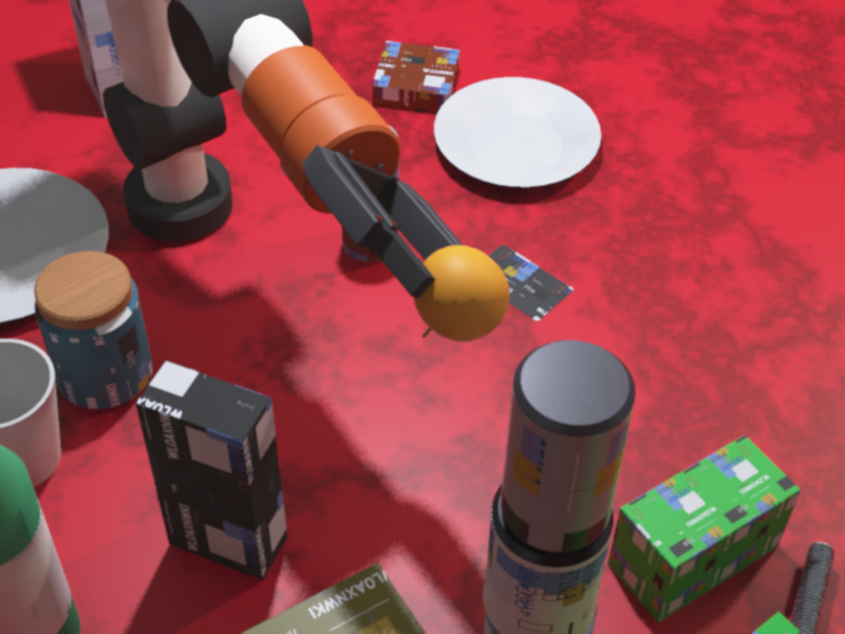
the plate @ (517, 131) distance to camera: 136.7 cm
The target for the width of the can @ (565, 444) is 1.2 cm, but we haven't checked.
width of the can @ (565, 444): 6.3 cm
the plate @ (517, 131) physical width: 16.6 cm
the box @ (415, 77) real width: 8.1 cm
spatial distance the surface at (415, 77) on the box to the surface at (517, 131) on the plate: 12 cm
